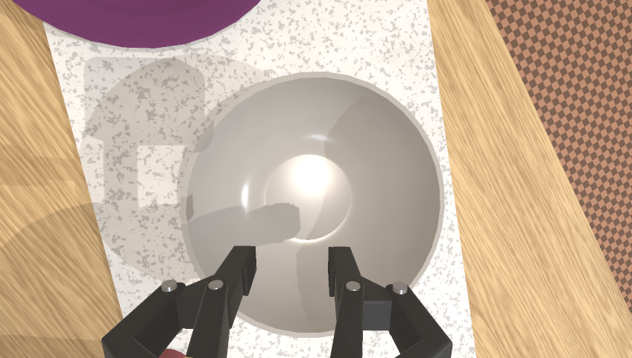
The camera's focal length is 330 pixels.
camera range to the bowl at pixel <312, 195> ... 22.4 centimetres.
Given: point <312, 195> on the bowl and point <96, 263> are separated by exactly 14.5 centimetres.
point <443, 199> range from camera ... 19.2 centimetres.
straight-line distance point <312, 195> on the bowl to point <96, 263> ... 14.5 centimetres.
